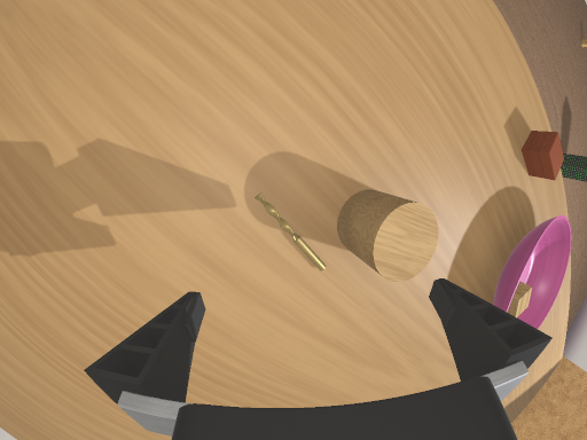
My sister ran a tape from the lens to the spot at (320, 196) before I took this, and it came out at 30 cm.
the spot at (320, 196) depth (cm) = 30
